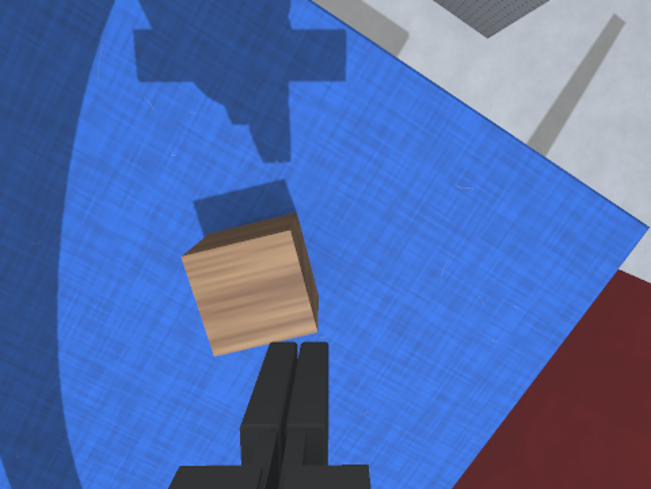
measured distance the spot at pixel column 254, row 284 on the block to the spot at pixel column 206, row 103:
11.5 centimeters.
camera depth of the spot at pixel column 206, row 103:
26.7 centimeters.
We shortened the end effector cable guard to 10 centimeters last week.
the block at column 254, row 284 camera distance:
23.3 centimeters.
